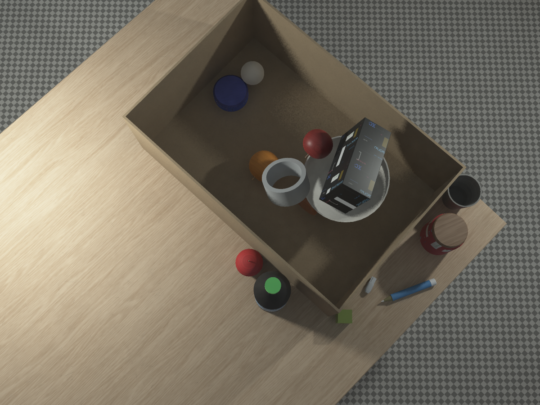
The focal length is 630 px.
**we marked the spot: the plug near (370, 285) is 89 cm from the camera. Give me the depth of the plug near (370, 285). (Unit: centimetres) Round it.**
89 cm

